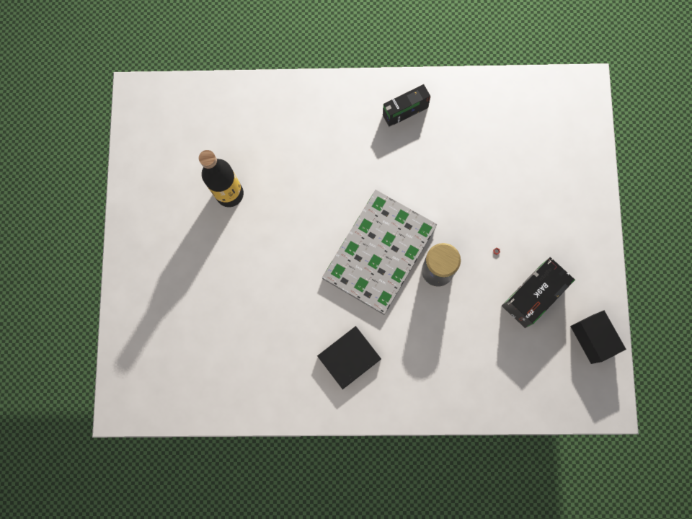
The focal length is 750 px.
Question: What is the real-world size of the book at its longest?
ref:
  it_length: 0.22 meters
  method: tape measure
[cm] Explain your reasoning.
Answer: Physical size = 22.0 cm (as stated)
There's nothing to calculate: the length is 22.0 cm.
